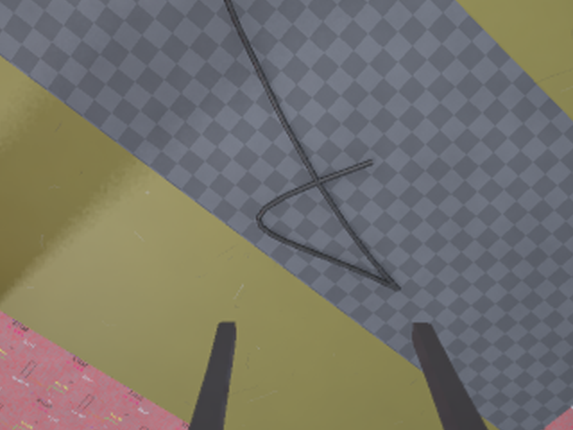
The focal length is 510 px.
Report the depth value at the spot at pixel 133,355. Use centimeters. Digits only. 49.4
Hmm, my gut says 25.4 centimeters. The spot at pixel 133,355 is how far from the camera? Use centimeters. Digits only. 49.4
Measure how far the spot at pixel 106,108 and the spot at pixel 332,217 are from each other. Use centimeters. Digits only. 20.3
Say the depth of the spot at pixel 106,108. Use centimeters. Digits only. 39.9
